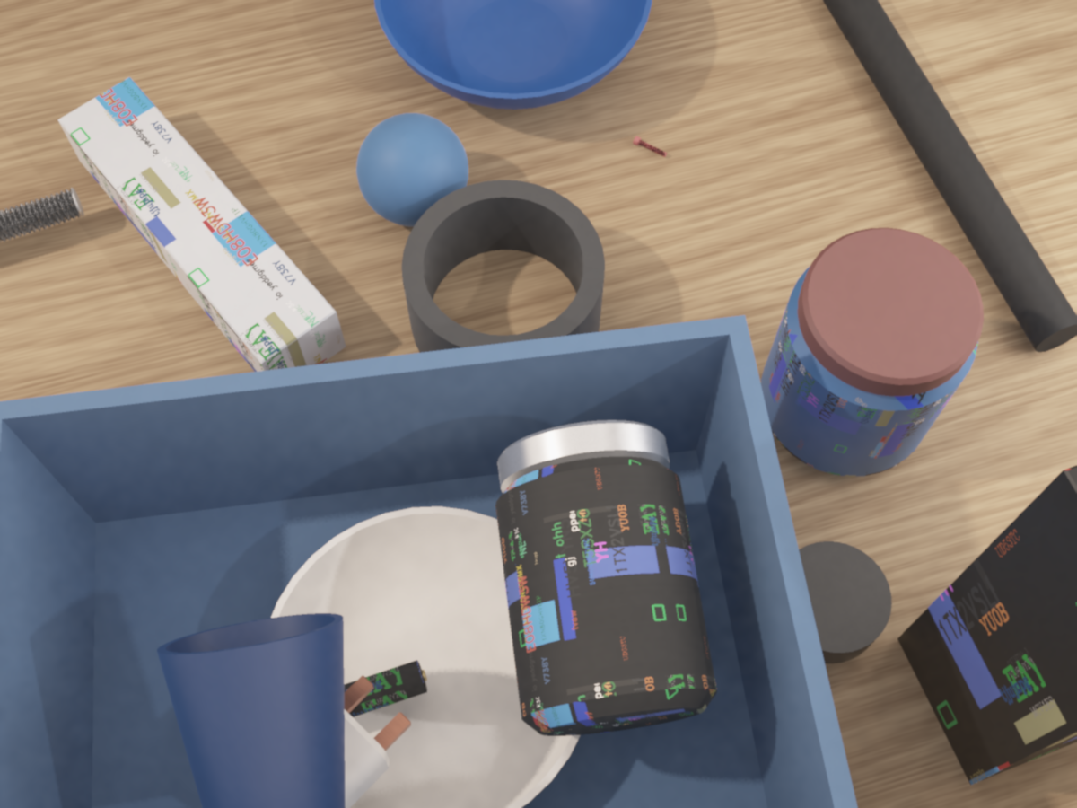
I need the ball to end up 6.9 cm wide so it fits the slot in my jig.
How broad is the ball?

About 5.4 cm

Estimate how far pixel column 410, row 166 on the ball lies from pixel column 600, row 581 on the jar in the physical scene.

About 25 cm

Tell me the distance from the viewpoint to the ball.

About 62.6 cm

